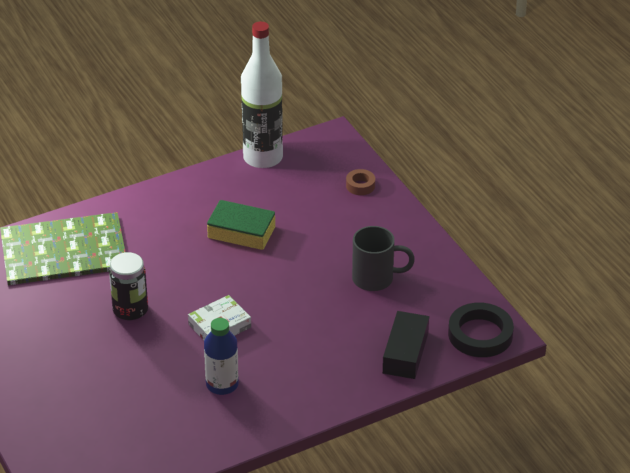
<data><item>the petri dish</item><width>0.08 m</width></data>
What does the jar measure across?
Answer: 0.06 m
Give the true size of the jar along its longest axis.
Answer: 0.12 m
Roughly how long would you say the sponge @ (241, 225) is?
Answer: 0.12 m
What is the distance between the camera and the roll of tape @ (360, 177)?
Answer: 3.54 m
